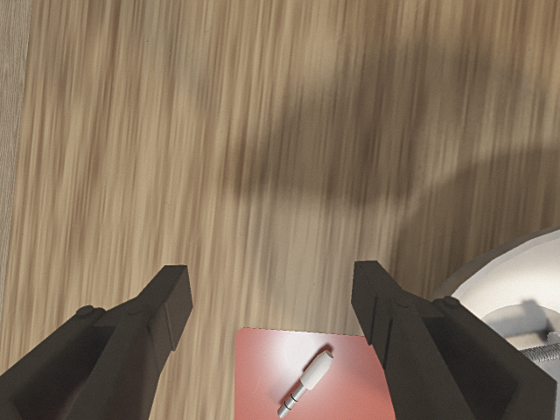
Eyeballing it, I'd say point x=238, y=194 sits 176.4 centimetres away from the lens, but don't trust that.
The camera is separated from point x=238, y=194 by 20.2 centimetres.
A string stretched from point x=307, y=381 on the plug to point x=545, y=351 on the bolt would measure 14 centimetres.
